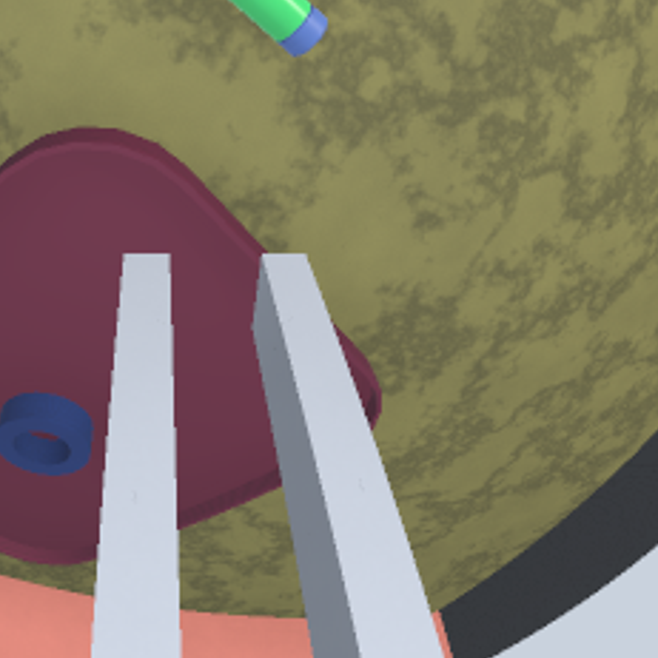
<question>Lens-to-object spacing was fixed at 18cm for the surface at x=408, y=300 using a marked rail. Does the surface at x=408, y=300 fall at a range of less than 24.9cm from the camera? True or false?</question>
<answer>True.</answer>
